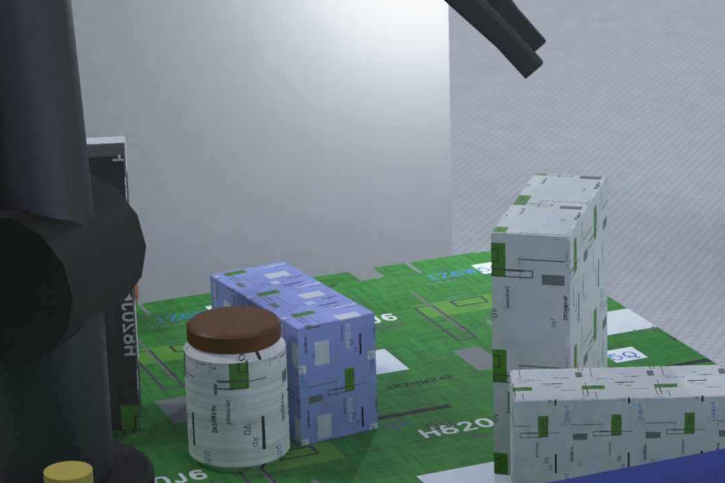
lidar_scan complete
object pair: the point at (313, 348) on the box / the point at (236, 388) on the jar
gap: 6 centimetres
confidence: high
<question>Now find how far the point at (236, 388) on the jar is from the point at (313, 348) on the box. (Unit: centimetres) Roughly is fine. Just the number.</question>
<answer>6</answer>
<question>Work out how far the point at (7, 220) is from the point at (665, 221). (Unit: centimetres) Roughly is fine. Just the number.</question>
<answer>233</answer>
